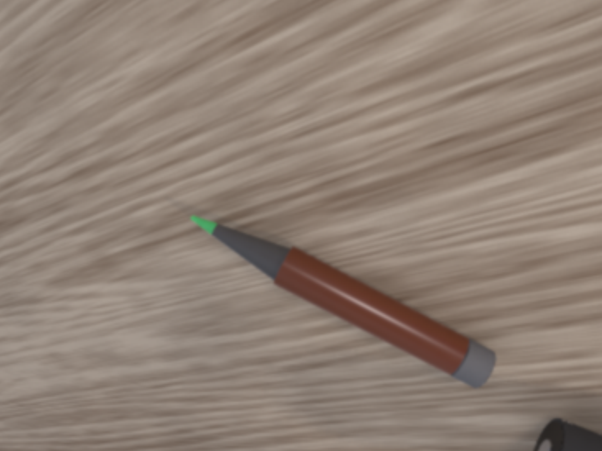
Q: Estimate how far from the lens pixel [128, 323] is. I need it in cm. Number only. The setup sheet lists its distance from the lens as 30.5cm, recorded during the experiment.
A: 30.5
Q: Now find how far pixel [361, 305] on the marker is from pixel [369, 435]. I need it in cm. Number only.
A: 11.3
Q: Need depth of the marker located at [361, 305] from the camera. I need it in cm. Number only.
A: 21.2
